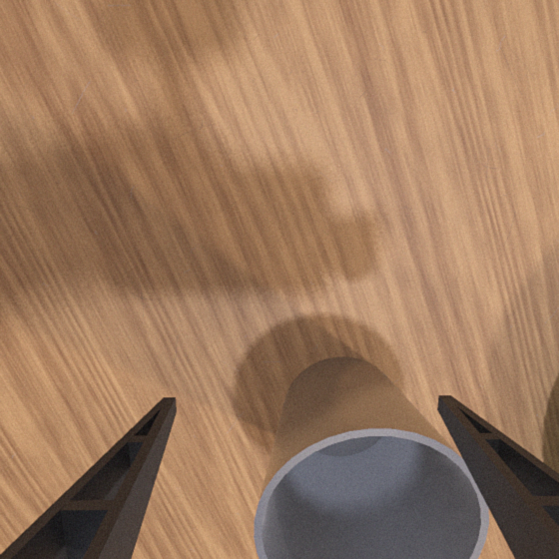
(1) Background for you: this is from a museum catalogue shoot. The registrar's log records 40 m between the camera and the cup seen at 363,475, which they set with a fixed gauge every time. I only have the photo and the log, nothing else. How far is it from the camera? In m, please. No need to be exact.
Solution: I think there's been a mix-up: it looks like 0.25 m, not 40 m.
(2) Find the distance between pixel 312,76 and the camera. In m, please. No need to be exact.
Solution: Around 0.21 m.
